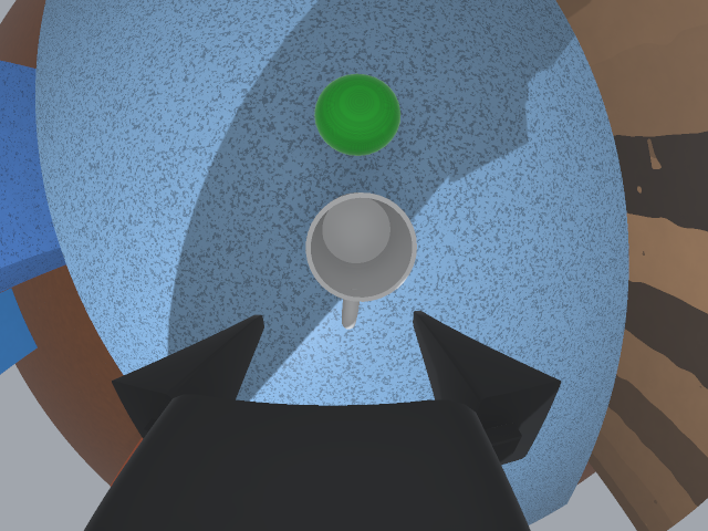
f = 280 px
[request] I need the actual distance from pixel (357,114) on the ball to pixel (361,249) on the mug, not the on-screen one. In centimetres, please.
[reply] 12
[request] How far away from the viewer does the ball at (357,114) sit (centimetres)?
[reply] 16
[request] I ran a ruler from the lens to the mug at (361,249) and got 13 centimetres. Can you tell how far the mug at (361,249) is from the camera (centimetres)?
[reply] 13
